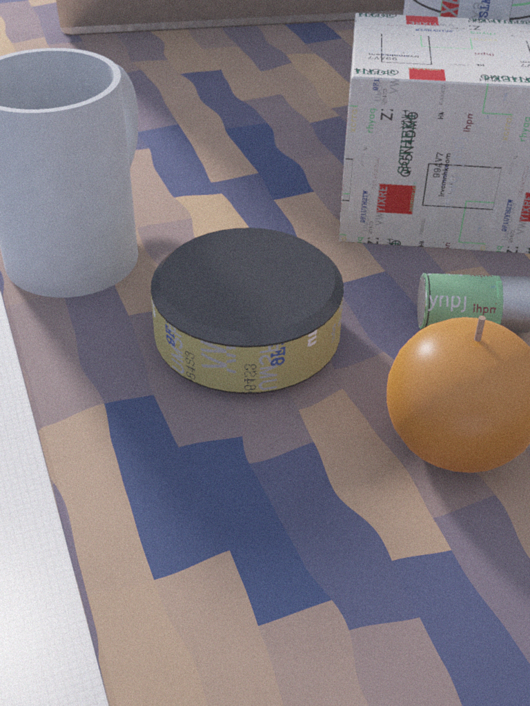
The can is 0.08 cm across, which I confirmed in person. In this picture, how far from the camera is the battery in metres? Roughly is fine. 0.4 meters
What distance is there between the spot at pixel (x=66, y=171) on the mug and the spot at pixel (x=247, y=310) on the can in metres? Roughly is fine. 0.1 meters
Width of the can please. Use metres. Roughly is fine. 0.08 cm can't be right. It looks like about 0.08 meters.
